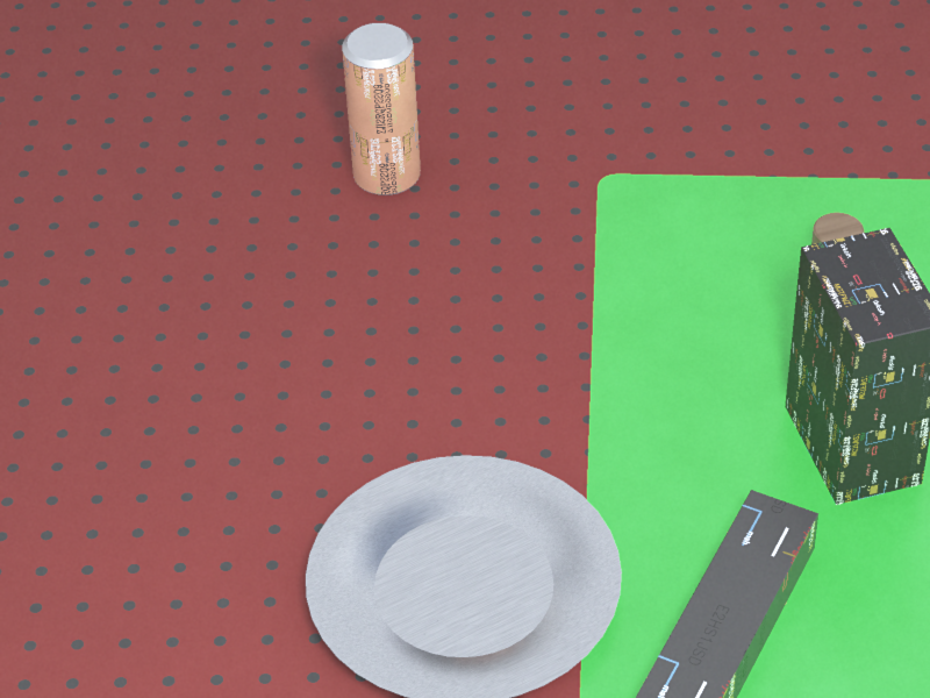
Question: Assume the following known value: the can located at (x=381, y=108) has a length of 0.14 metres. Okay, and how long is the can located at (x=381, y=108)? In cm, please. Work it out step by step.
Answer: True size ≈ 14.0 cm, as given
So the length is 14.0 cm.
